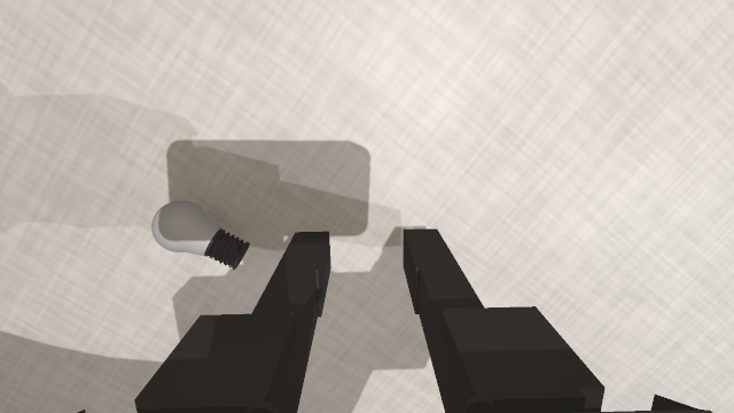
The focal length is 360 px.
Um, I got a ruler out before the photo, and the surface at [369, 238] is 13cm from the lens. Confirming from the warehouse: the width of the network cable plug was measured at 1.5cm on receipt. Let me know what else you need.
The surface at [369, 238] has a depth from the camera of 13cm.
